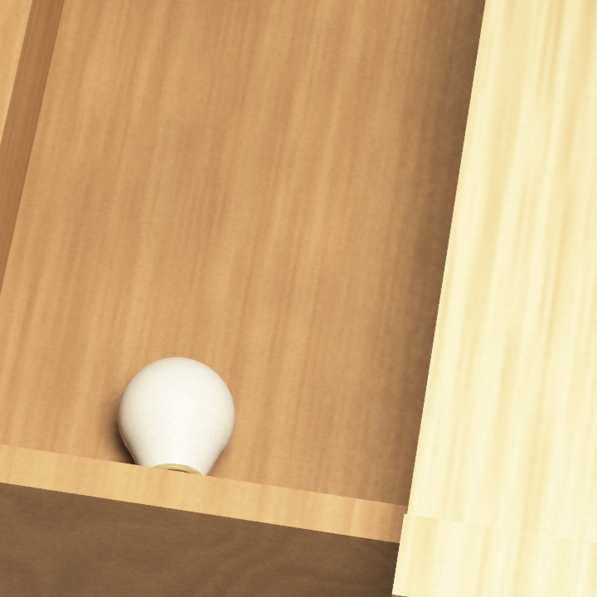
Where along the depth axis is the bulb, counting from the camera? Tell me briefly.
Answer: Somewhere near 82 cm.
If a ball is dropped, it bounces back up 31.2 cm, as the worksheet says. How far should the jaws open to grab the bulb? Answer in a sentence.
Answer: That'd be about 2.3 cm.
